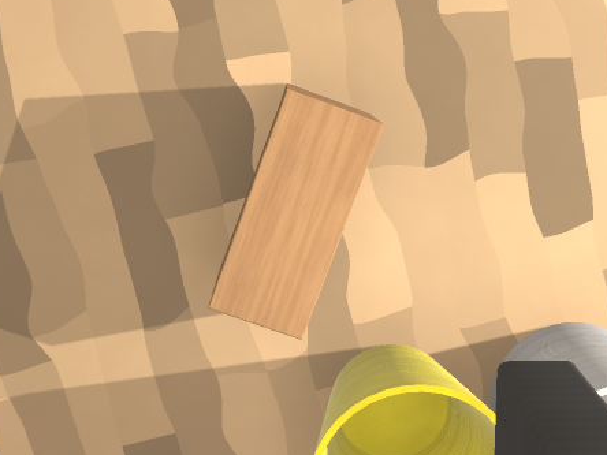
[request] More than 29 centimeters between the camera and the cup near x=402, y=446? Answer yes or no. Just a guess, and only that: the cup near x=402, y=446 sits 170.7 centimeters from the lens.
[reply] Yes
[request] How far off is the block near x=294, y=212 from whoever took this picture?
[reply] The distance between the lens and the block near x=294, y=212 is 36.9 centimeters.
